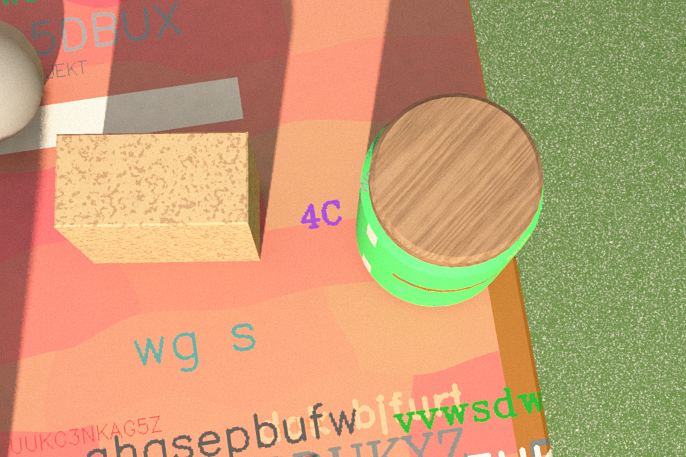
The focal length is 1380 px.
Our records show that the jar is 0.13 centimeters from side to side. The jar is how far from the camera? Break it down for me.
0.13 centimeters can't be right, so I'll go by the picture.
Real size ≈ 6.8 cm
Opposite edges: (360, 190), (540, 210)
Size in pixels = sqrt((540 - 360)^2 + (210 - 190)^2) = 181 px
Depth = focal length * real size / size in pixels = 1380 * 6.8 / 181 = 51.8 cm
